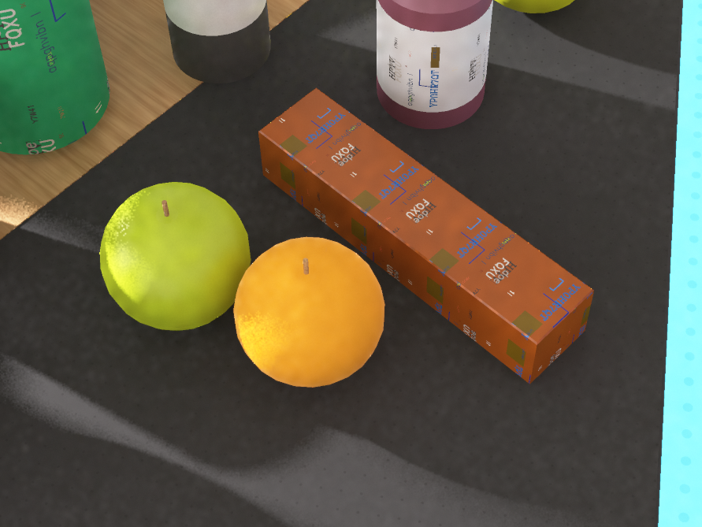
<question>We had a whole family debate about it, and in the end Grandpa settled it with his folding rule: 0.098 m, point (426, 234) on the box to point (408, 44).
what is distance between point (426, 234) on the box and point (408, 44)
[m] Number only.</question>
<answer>0.098</answer>
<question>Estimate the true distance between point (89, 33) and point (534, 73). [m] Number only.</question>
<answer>0.23</answer>
